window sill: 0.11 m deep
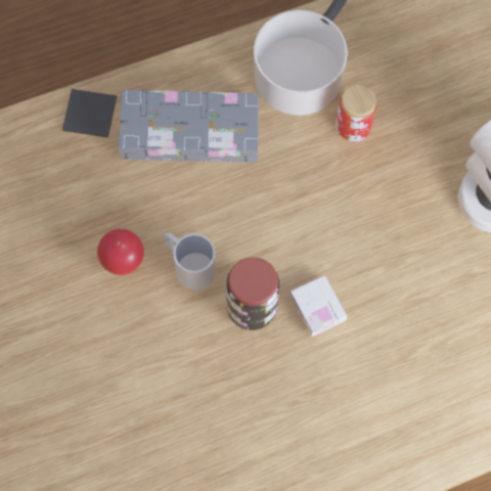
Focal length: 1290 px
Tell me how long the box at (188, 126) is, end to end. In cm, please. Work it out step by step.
Depth: about 234.1 cm
Opposite edges: (120, 124), (257, 128)
Size in the image = sqrt((257 - 120)^2 + (128 - 124)^2) = 137 px
Actual size = depth * size in the image / focal length = 234.1 * 137 / 1290 = 24.9 cm
